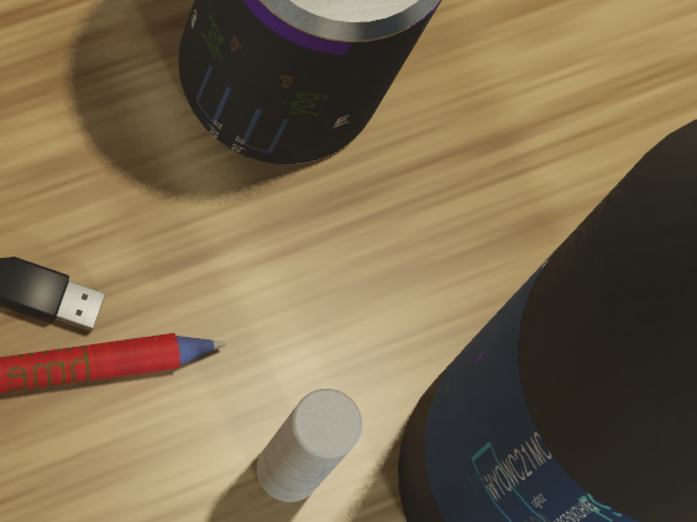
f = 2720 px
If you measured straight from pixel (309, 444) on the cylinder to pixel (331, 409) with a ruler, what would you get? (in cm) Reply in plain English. I'd say 1.2 cm.
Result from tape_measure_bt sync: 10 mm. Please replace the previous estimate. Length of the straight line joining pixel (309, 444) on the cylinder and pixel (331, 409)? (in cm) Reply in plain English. I get 1 cm.
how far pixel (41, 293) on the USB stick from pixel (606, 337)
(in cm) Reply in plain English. Straight line: 20.8 cm.
